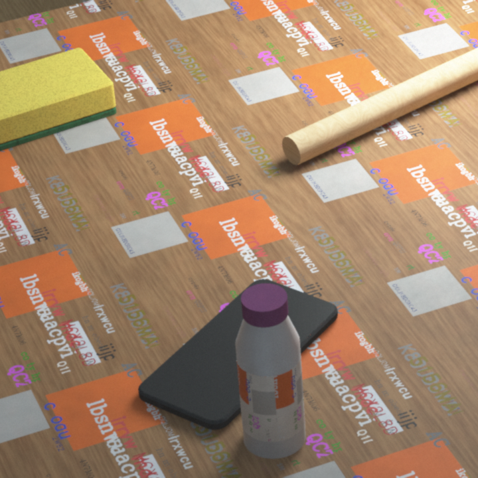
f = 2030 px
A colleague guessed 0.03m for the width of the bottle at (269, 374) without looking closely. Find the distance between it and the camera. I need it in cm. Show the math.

Actual size ≈ 4.2 cm
Edge pixels: (237, 373), (301, 368)
Size in the image = √((301 - 237)² + (373 - 368)²) = 64 px
Depth = focal length · actual size / size in the image = 2030 · 4.2 / 64 = 133.2 cm
